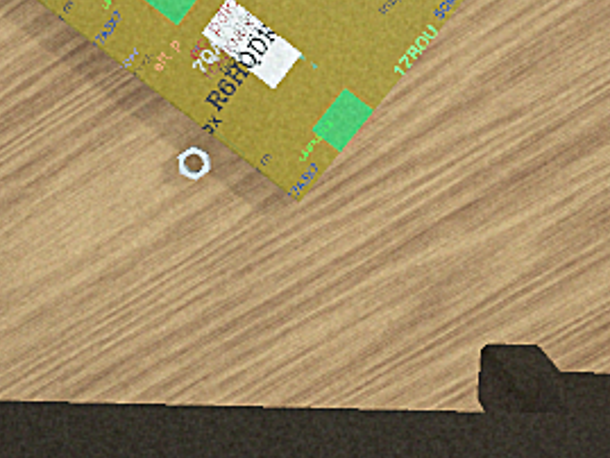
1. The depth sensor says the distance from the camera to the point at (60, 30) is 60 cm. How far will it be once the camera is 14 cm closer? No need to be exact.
46 cm.
